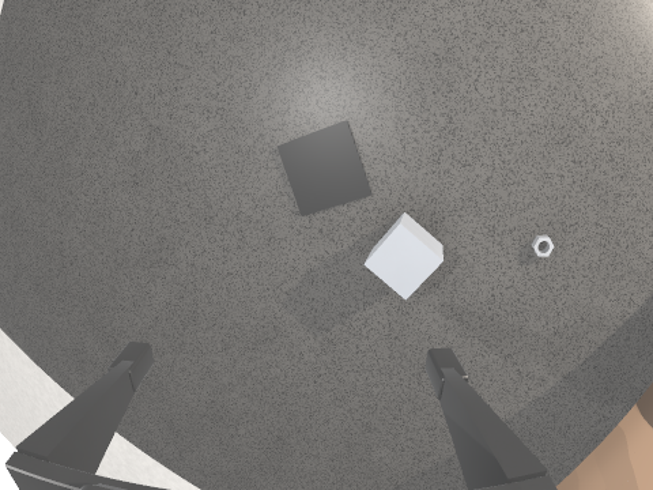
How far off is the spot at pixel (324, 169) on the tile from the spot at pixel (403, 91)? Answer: The spot at pixel (324, 169) on the tile and the spot at pixel (403, 91) are 11.2 cm apart.
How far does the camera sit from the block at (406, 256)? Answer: The range from the camera to the block at (406, 256) is 34.8 cm.
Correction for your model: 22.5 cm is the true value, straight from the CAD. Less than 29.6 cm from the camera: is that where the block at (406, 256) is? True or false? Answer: true
